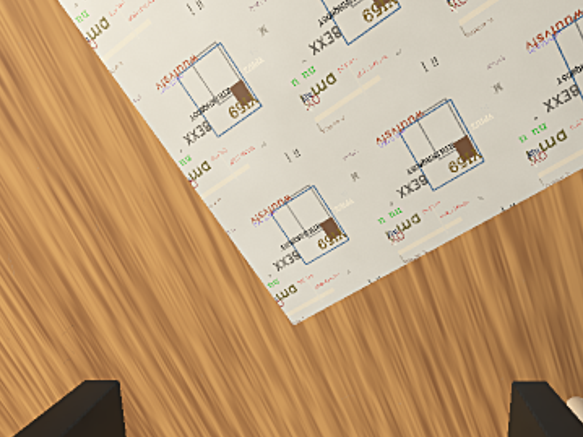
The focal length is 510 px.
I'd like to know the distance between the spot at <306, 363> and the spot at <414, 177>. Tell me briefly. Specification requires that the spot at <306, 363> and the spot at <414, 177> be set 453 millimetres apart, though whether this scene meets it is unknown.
It comes to 121 millimetres.
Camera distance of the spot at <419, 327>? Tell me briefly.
I'd estimate 261 millimetres.
